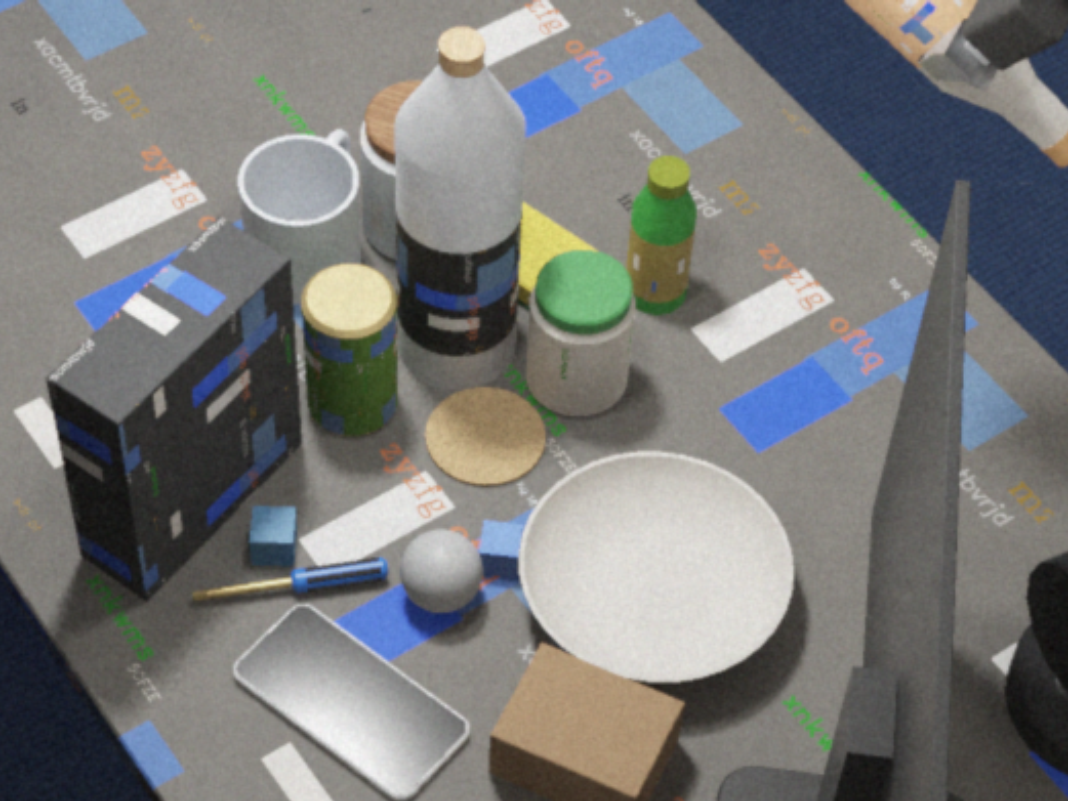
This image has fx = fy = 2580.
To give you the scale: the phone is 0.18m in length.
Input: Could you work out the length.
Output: 0.18m
